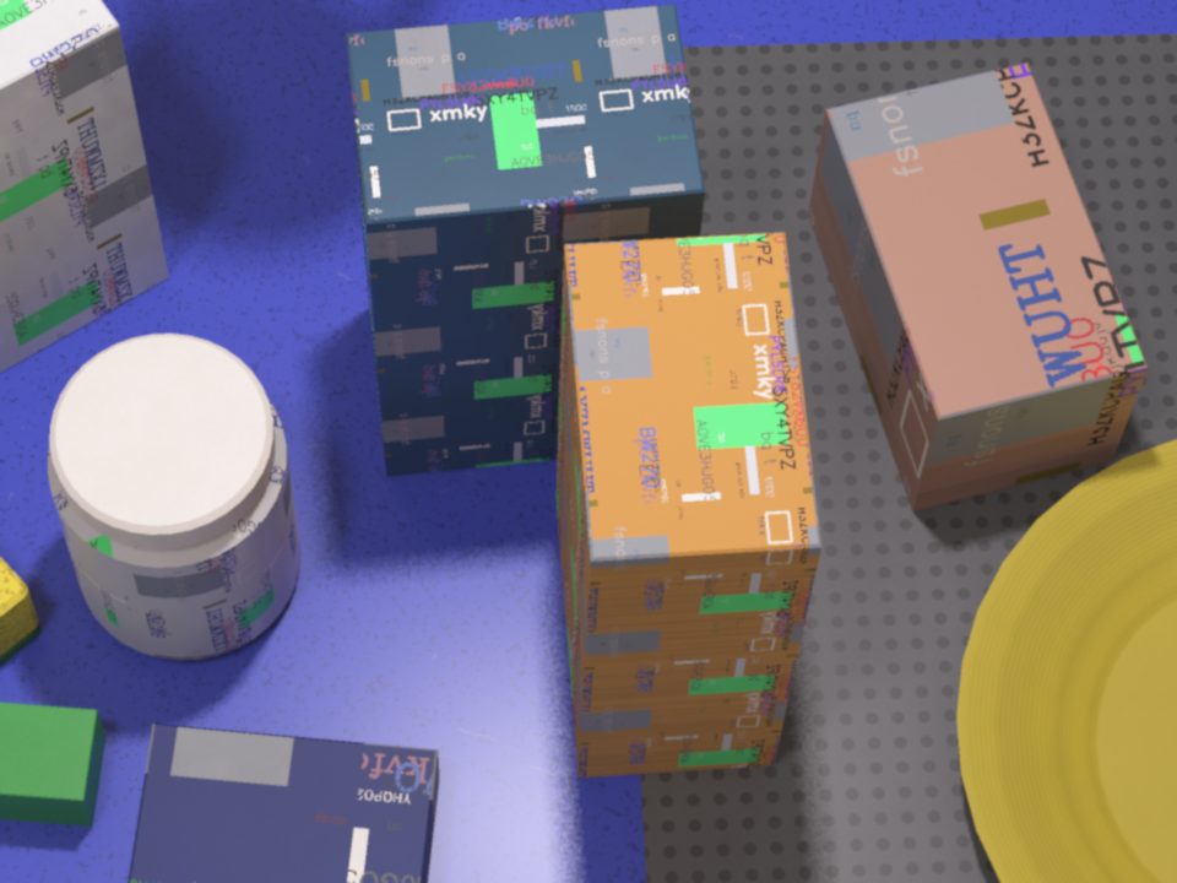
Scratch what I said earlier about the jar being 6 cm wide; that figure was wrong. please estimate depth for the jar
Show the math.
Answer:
Actual size ≈ 7.0 cm
Edges: (59, 516), (290, 477)
Size in pixels = √((290 - 59)² + (516 - 477)²) = 234 px
Focal length ≈ 3250 px
Distance = focal length · actual size / size in pixels = 3250 · 7.0 / 234 = 97.2 cm
